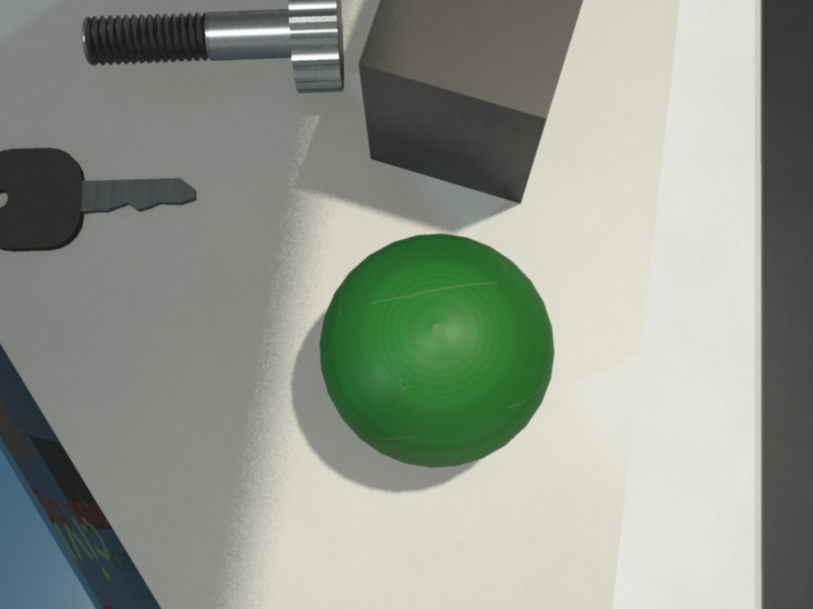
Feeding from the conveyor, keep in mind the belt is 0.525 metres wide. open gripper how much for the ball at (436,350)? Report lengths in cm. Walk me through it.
Distance ≈ 20.5 cm
Edges: (352, 428), (521, 271)
Size in the image = √((521 − 352)² + (428 − 271)²) = 231 px
Focal length ≈ 1170 px
Real size = distance × size in the image / focal length = 20.5 × 231 / 1170 = 4.0 cm
